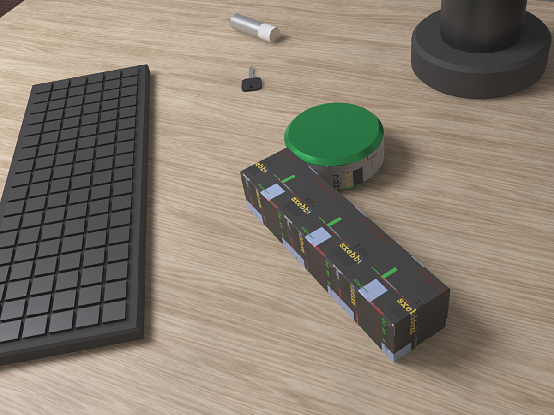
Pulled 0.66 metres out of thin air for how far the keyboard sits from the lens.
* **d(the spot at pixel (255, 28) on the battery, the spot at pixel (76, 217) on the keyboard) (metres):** 0.32
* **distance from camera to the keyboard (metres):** 0.52
